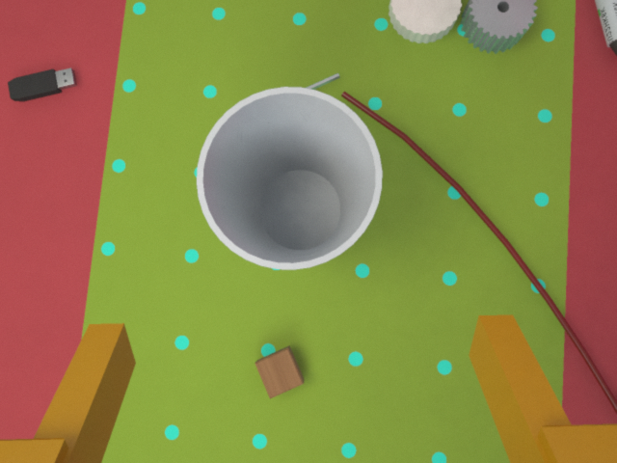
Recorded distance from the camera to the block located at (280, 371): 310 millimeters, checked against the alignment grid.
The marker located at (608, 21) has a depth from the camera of 329 millimeters.
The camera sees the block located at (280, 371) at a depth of 310 millimeters.
